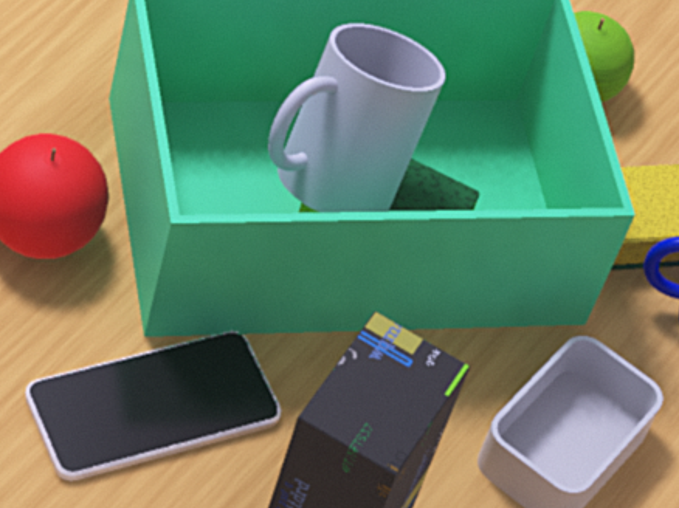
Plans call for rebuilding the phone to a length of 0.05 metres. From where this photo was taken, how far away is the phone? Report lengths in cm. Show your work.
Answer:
Physical span ~ 14.9 cm
Opposite edges: (41, 434), (263, 375)
Span in the image = sqrt((263 - 41)**2 + (434 - 375)**2) = 230 px
Focal length ~ 2590 px
Distance = focal length * physical span / span in the image = 2590 * 14.9 / 230 = 167.8 cm
